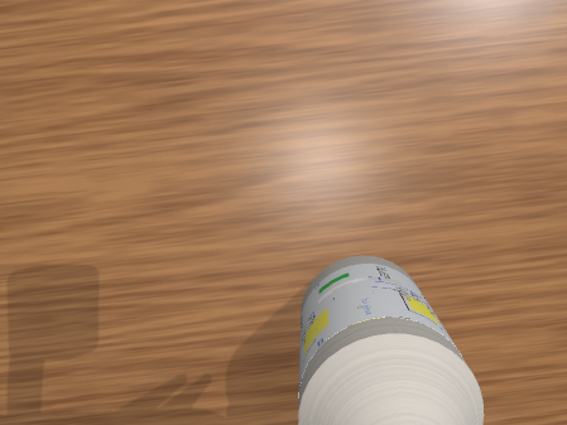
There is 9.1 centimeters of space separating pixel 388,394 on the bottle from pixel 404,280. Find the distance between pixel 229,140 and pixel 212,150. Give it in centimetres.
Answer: 1 centimeter
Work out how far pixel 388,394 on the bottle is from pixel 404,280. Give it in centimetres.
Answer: 9.1 centimeters
